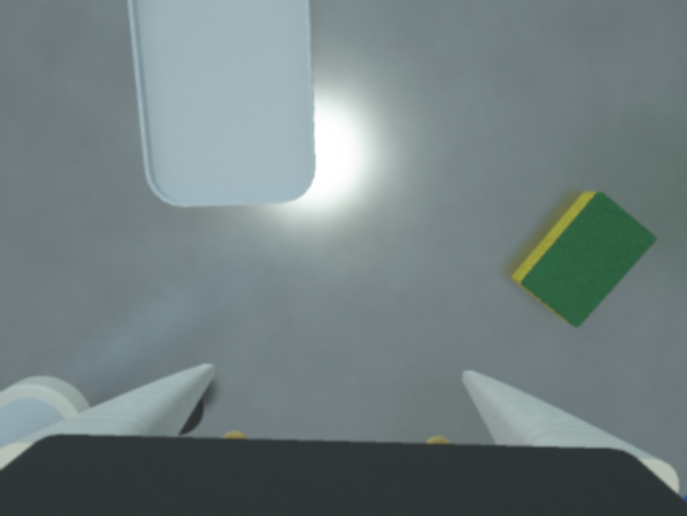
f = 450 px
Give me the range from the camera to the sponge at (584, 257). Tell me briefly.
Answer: Somewhere near 365mm.
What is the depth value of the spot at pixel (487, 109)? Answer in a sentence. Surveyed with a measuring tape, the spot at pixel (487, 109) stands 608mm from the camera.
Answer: The depth is 608mm.
